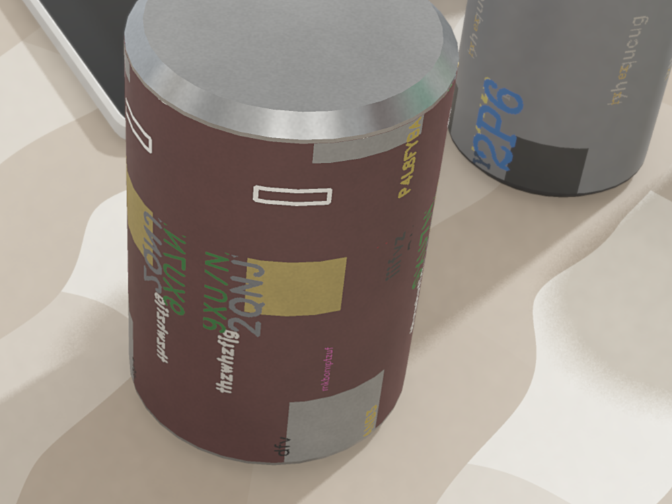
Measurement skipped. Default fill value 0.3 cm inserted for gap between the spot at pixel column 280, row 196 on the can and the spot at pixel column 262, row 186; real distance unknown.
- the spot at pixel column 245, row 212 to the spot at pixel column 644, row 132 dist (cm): 18.4
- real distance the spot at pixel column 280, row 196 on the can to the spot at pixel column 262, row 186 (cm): 0.4
